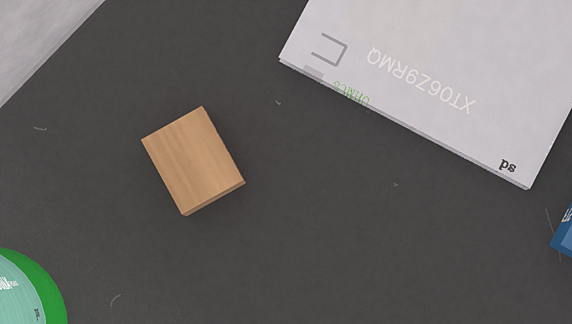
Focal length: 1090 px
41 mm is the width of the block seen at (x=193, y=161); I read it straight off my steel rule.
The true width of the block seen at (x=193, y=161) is 41 mm.
